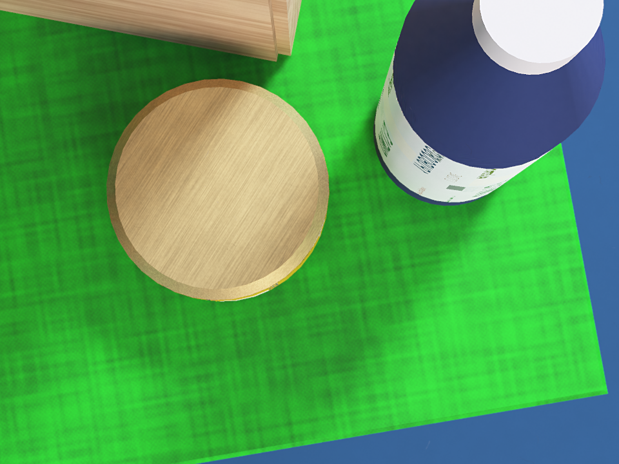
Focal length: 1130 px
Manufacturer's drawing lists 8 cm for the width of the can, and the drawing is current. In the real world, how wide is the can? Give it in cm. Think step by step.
Real span ≈ 8.0 cm (given)
So the width is 8.0 cm.
